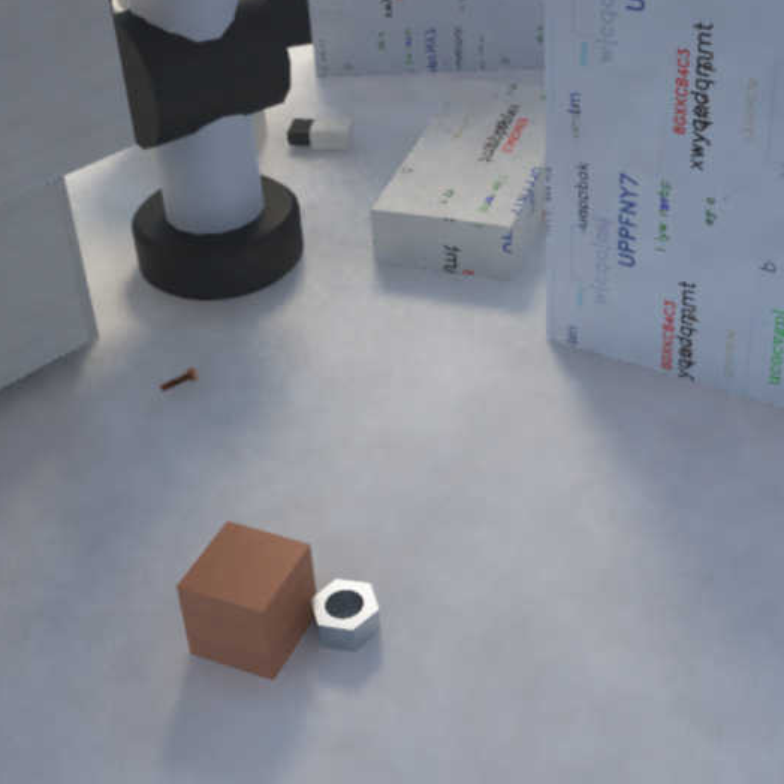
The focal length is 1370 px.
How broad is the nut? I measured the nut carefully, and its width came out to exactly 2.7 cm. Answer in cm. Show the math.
Physical span = 2.7 cm (as stated)
There's nothing to calculate: the width is 2.7 cm.
